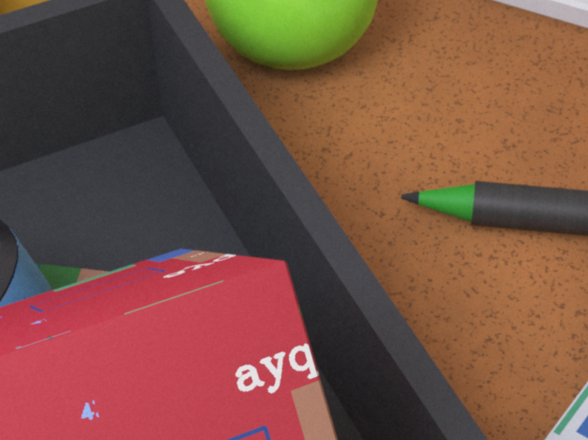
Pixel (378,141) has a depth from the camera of 24.3 in.
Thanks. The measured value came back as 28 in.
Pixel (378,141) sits 28 in from the camera.
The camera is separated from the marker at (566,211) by 25.6 in.
